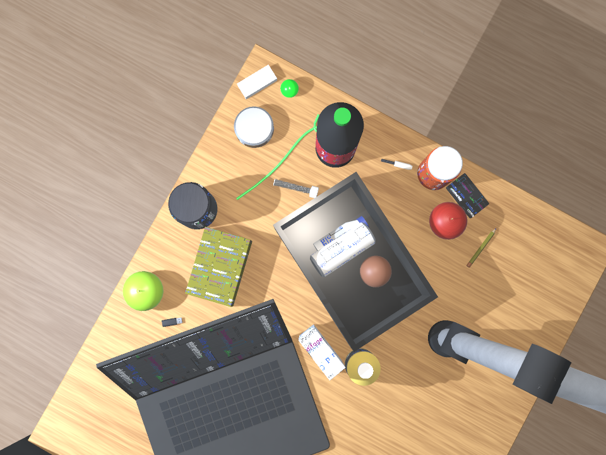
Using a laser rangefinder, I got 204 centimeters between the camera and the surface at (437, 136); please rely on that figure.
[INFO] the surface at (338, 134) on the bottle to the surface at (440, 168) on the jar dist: 20 centimeters
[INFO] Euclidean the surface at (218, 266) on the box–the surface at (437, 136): 92 centimeters
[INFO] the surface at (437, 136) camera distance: 204 centimeters
